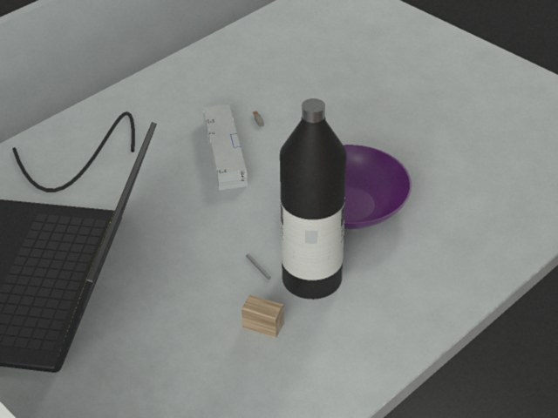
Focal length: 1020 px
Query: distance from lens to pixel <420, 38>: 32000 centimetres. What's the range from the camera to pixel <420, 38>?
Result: About 196 centimetres, going by the photo. Is 32000 centimetres a typo?
